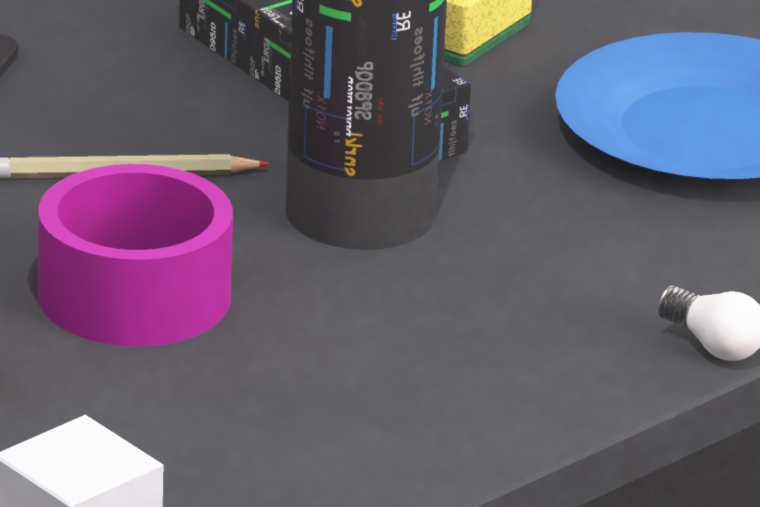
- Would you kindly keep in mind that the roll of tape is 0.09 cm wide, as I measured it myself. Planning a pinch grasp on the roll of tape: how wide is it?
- Roughly 0.09m. The 0.09 cm figure must have the wrong number or unit.
